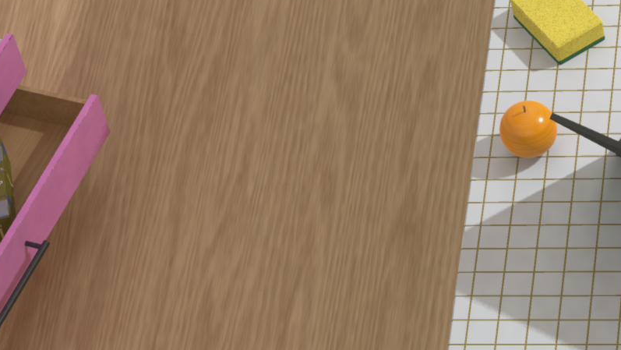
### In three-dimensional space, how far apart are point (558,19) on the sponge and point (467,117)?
1.08 m

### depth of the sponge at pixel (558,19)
3.9 m

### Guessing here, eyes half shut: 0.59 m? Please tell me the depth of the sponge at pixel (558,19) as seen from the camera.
3.9 m

